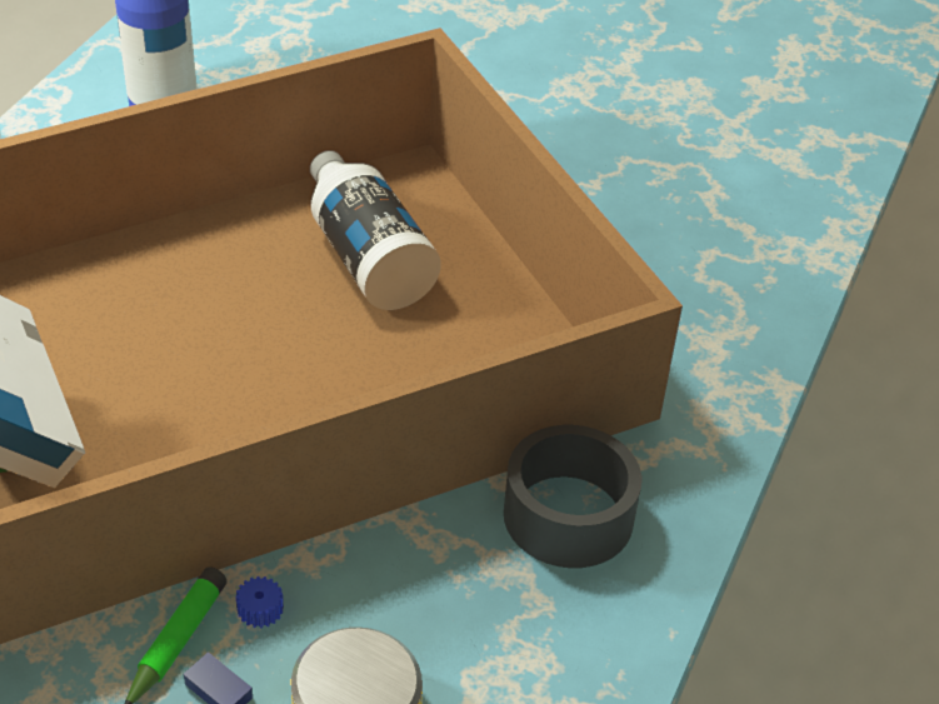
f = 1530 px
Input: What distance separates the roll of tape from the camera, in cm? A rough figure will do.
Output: 113 cm.
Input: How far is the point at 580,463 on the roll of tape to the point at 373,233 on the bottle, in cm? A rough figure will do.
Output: 26 cm.
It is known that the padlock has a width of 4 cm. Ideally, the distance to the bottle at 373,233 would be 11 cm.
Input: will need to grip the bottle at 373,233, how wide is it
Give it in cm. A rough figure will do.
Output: 7 cm.
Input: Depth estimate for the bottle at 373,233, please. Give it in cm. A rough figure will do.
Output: 124 cm.
